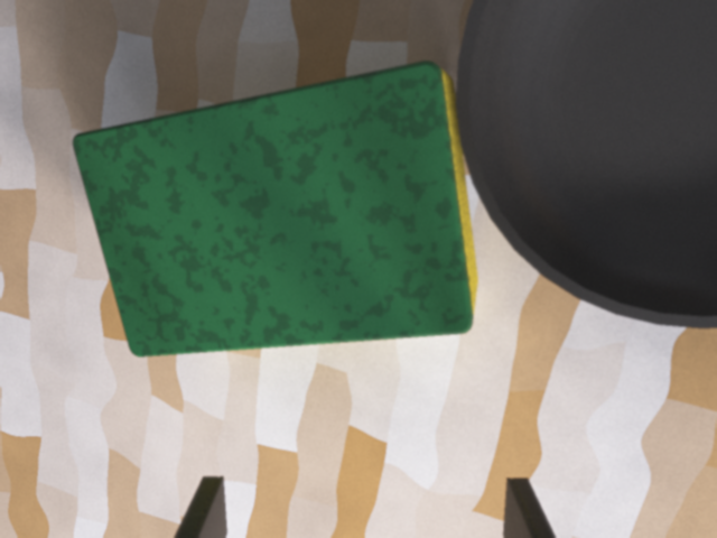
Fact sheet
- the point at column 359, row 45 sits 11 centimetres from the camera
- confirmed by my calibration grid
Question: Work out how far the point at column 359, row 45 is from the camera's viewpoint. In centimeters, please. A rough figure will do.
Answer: 11 centimetres from the camera.

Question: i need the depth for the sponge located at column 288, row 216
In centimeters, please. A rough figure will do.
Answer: That's 9 centimetres.

